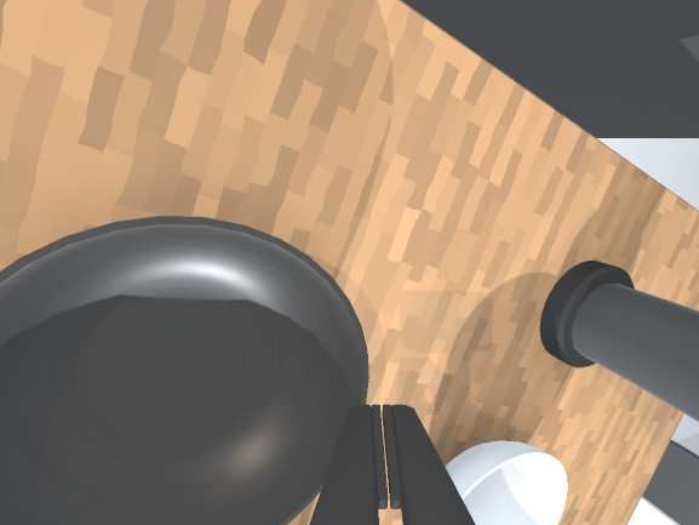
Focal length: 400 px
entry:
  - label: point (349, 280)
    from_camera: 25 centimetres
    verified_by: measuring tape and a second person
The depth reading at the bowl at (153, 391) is 21.5 centimetres.
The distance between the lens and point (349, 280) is 25 centimetres.
